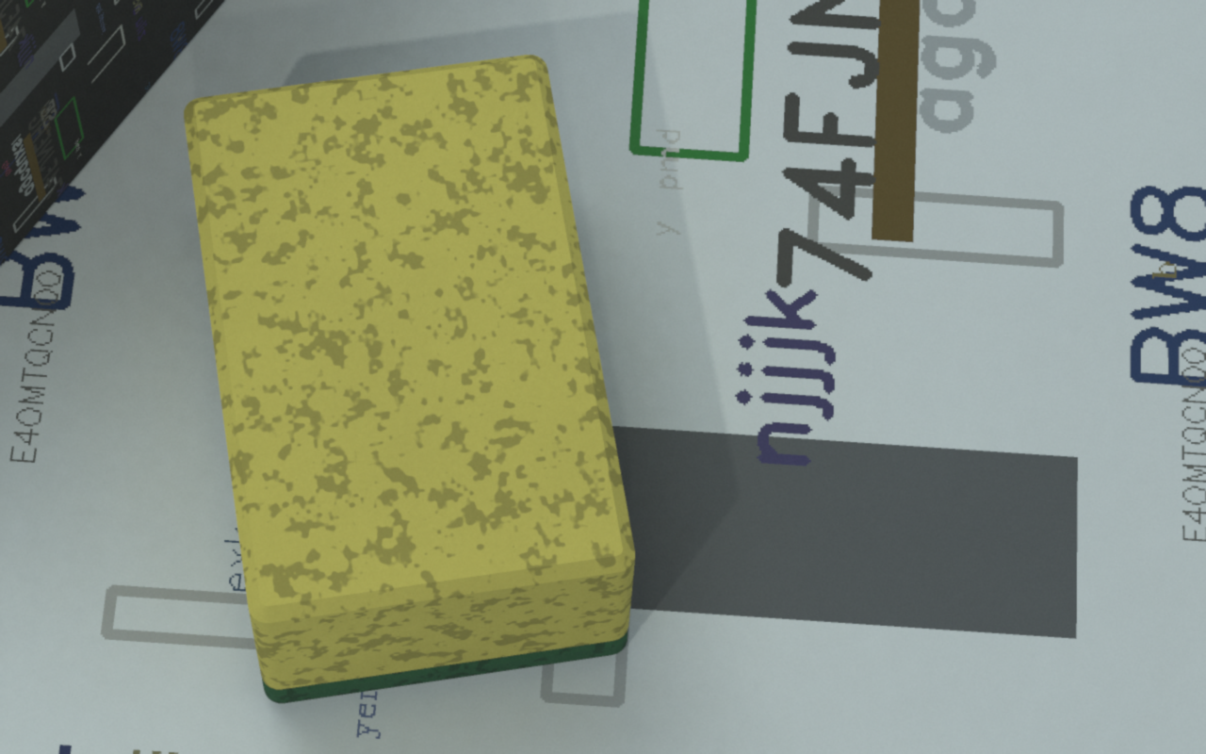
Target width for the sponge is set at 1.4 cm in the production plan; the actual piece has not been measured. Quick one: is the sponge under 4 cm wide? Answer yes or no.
No.
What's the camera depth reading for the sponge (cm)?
About 55.2 cm.
